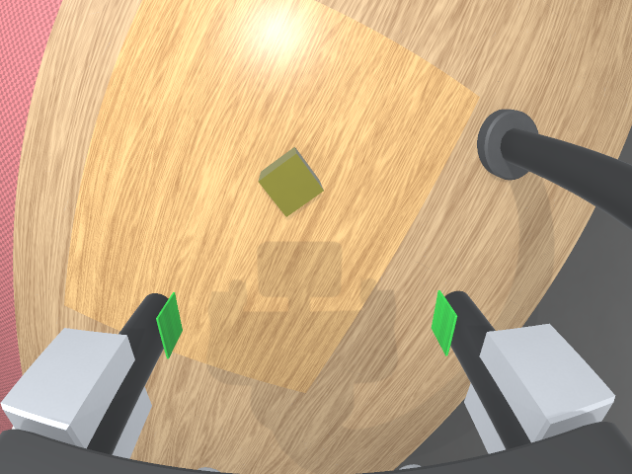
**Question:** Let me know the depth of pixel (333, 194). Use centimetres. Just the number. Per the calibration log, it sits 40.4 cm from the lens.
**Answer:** 40.4

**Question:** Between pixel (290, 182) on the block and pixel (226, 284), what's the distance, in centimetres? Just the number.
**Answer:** 17.2

